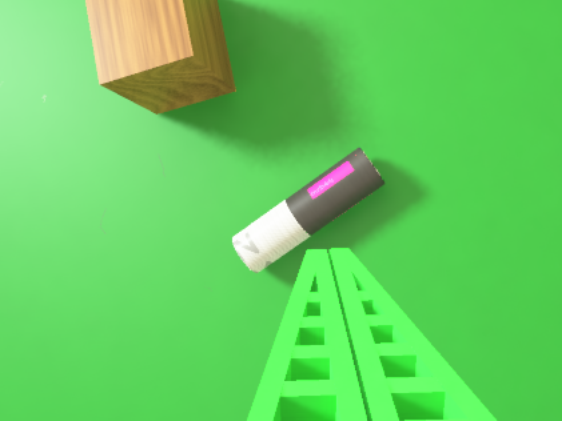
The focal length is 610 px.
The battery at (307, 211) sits 24.3cm from the camera.
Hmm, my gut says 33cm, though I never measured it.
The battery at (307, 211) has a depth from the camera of 24.3cm.
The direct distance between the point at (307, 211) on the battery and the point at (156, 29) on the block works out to 9.1cm.
